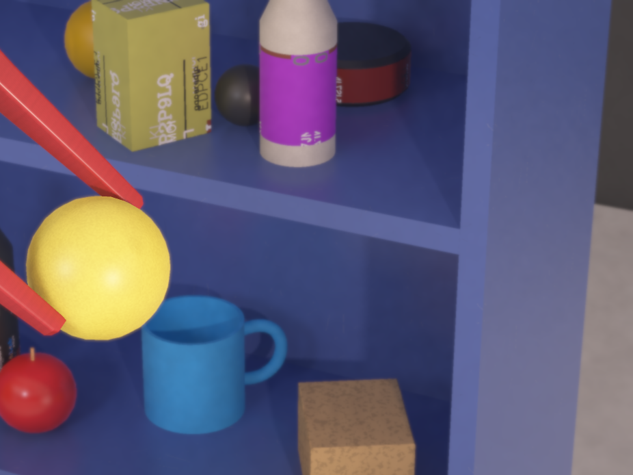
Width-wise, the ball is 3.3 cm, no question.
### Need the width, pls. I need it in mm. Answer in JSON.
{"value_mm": 33}

